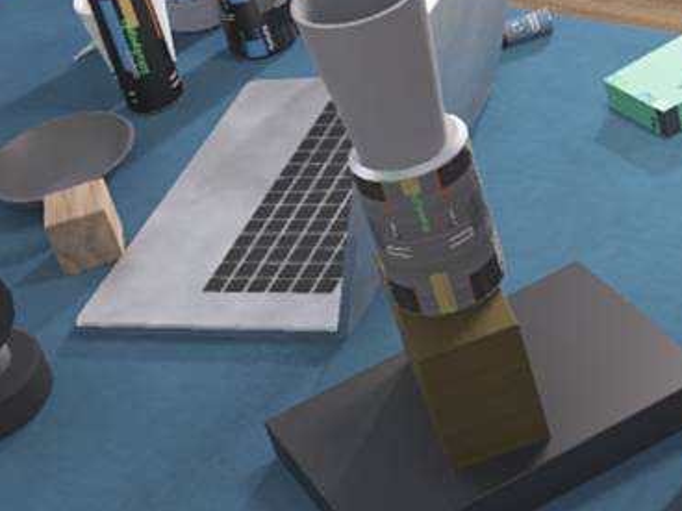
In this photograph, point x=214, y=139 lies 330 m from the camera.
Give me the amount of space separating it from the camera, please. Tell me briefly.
It looks closer to 1.9 m, so I'd double-check that 330 m.

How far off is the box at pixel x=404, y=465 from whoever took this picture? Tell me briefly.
It's about 1.4 m away.

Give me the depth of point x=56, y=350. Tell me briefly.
The camera is 1.7 m from point x=56, y=350.

